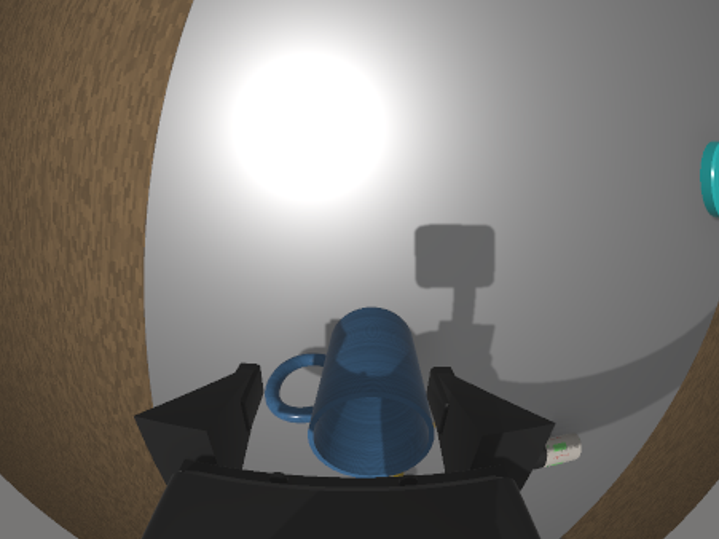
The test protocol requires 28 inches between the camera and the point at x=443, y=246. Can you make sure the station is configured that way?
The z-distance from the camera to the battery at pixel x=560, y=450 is 10.5 inches.
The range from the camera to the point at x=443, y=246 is 9.5 inches.
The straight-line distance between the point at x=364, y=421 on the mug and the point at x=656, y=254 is 12.7 inches.
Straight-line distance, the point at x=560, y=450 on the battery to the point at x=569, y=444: 0.6 inches.
